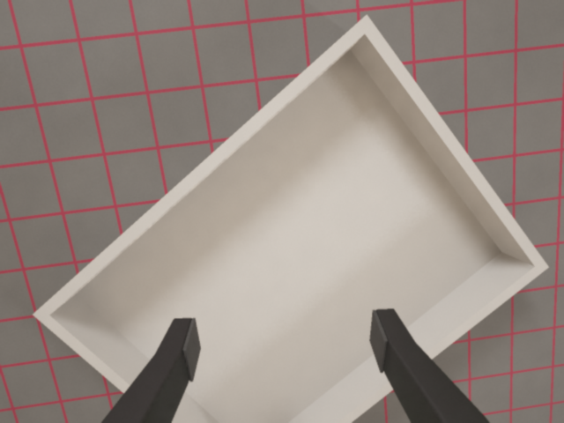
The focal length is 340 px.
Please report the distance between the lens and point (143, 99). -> roughly 0.18 m
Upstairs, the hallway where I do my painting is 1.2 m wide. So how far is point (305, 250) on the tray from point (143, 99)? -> roughly 0.12 m
